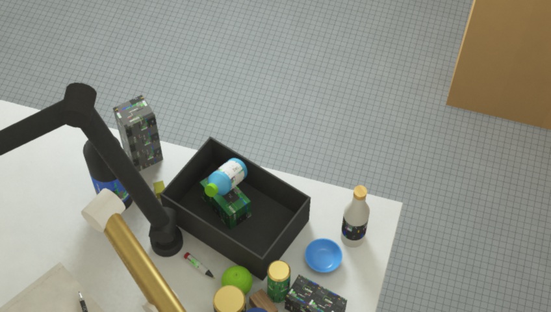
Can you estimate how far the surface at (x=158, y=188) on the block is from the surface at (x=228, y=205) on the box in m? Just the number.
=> 0.2
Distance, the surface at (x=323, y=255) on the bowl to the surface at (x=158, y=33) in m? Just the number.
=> 1.59
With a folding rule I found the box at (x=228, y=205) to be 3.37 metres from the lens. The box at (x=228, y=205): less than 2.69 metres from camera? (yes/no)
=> no
